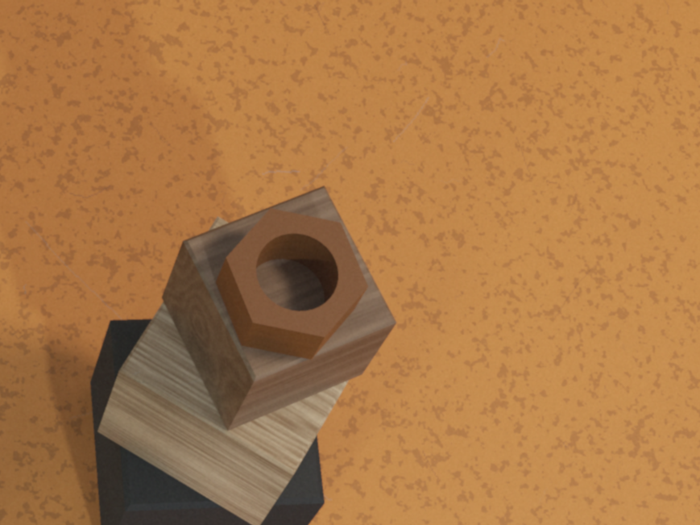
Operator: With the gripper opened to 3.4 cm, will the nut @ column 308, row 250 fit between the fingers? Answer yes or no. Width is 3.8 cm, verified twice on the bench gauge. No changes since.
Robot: no
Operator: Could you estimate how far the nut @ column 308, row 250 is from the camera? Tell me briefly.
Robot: Along the camera's viewing axis, the nut @ column 308, row 250 is 53.3 cm out.
